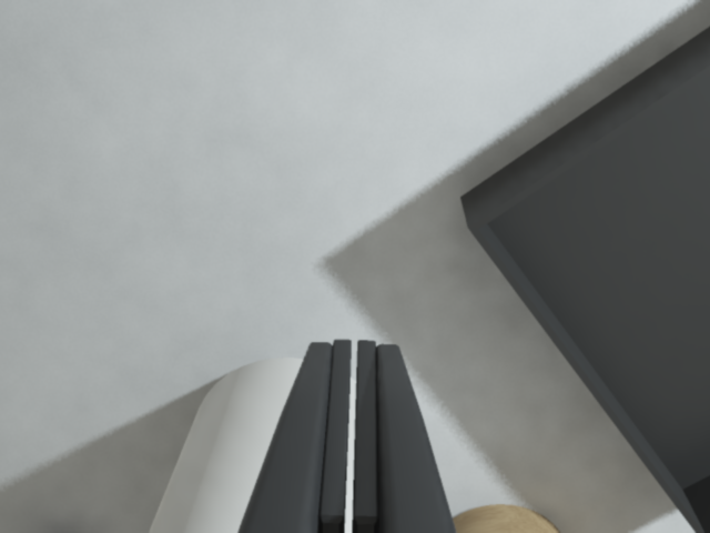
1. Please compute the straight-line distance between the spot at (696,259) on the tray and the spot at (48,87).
22.5 cm.
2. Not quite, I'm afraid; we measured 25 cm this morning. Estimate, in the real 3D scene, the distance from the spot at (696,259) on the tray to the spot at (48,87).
25 cm.
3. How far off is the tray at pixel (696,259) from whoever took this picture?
29.6 cm.
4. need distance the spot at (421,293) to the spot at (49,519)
20.7 cm.
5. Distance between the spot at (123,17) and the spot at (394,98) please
9.9 cm.
